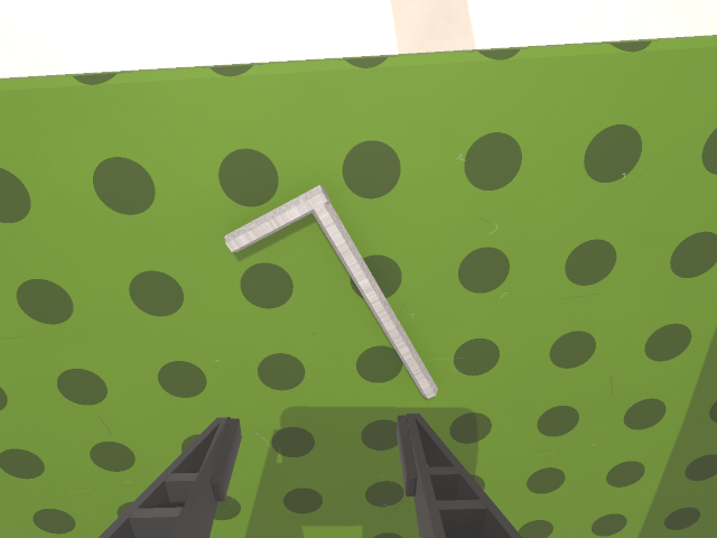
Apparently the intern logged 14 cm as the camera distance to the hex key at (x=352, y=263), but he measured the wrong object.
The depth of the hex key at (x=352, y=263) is 12 cm.
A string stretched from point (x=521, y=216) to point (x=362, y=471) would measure 11 cm.
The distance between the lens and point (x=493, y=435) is 16 cm.
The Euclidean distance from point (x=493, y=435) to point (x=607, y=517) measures 7 cm.
